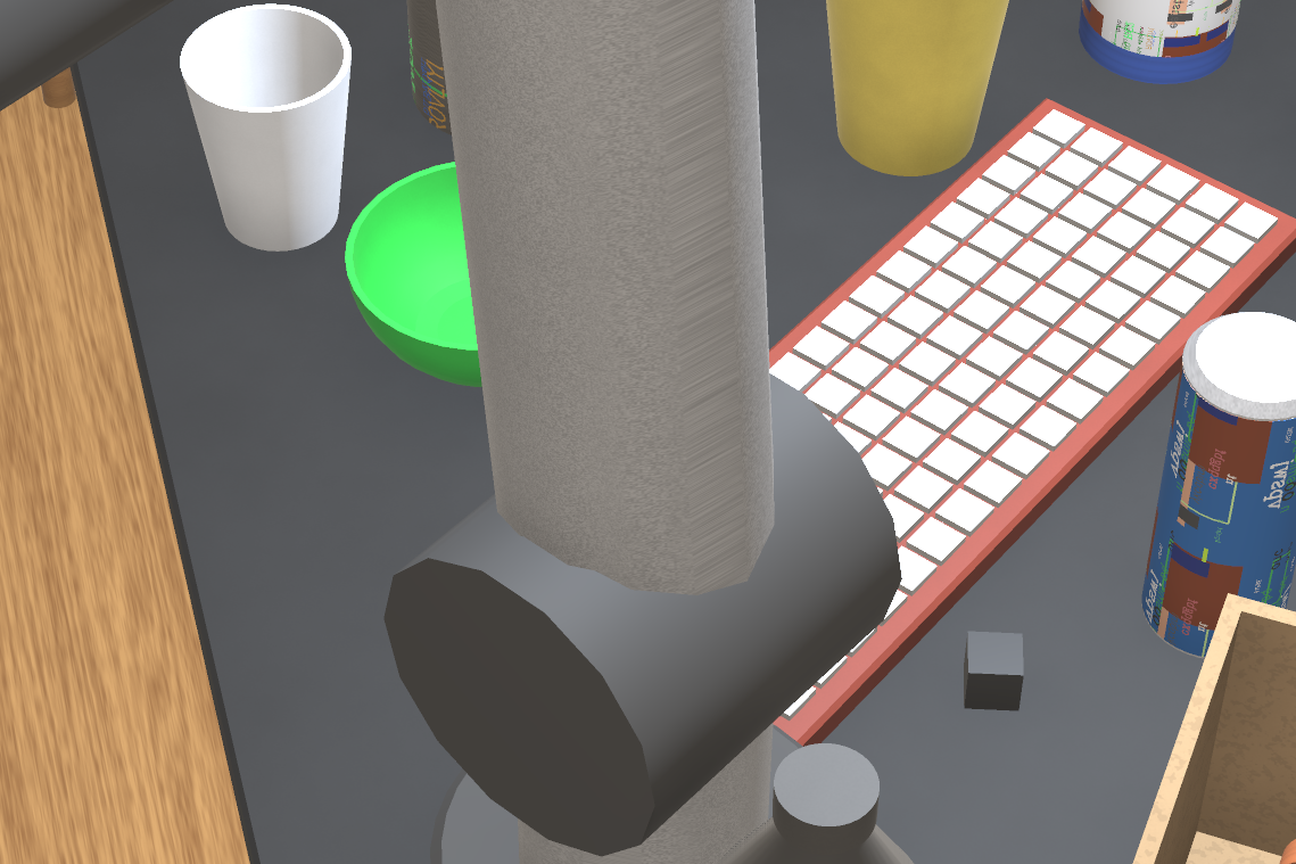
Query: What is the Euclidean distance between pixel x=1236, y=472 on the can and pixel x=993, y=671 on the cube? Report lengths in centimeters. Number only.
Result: 11.6
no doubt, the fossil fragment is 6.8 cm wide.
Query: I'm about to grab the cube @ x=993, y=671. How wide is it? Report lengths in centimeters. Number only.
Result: 2.1
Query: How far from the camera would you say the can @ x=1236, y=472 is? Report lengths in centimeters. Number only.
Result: 115.7
